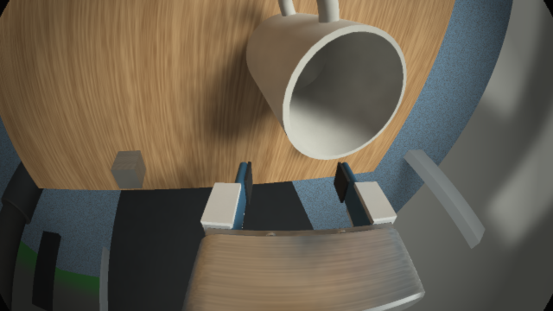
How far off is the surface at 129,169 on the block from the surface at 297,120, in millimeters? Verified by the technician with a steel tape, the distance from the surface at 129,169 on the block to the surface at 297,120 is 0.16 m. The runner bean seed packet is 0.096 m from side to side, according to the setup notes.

160 millimeters

